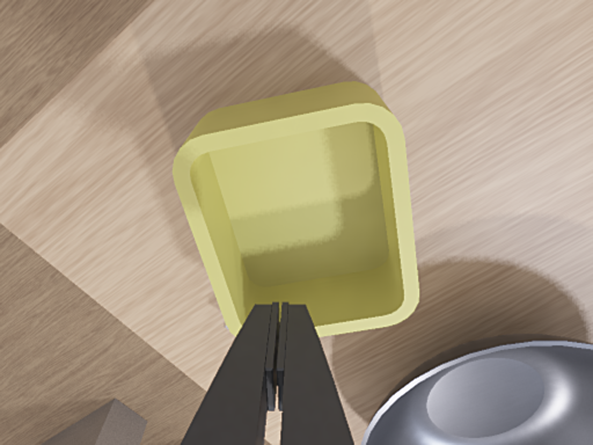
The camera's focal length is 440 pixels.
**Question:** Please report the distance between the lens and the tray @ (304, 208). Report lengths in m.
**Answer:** That's 0.24 meters.

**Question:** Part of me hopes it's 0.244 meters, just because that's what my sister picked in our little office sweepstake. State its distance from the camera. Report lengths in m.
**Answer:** It's about 0.24 meters away.

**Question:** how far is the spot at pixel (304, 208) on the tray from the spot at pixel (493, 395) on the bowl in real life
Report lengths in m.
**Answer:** They're about 0.196 meters apart.

